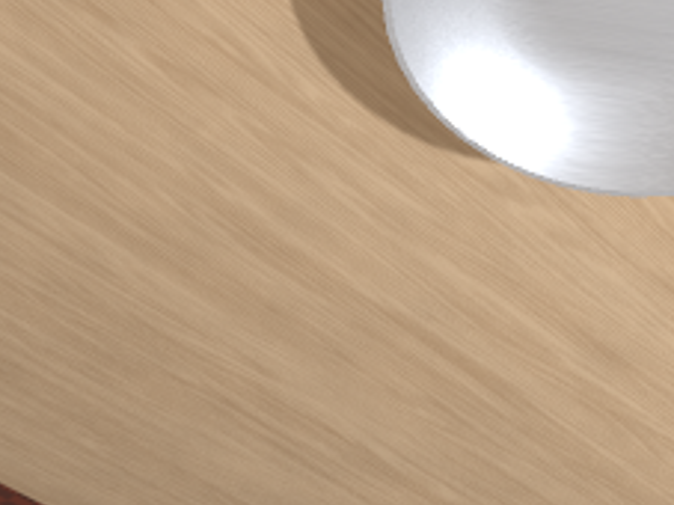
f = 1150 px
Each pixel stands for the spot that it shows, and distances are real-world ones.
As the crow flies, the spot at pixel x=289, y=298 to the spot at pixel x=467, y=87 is 212 millimeters.
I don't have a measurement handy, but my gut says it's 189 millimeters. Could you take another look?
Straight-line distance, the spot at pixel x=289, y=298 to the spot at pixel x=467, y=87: 212 millimeters.
